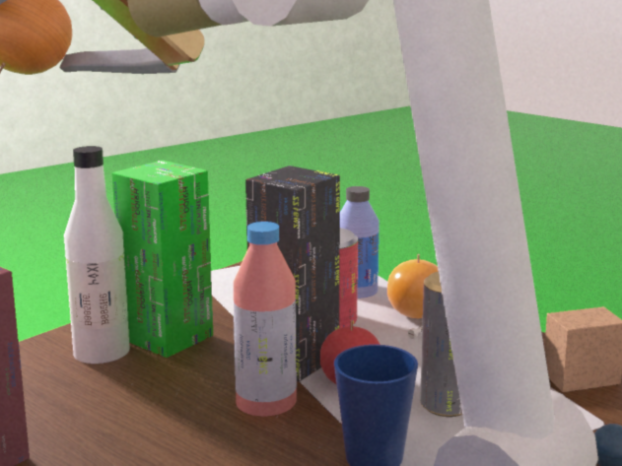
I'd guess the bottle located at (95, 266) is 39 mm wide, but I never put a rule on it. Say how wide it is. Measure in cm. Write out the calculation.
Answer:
Depth ≈ 94.2 cm
Opposite edges: (66, 256), (123, 252)
Size in pixels = √((123 − 66)² + (256 − 252)²) = 57 px
Focal length ≈ 890 px
Actual size = depth × size in pixels ÷ focal length = 94.2 × 57 ÷ 890 = 6.0 cm
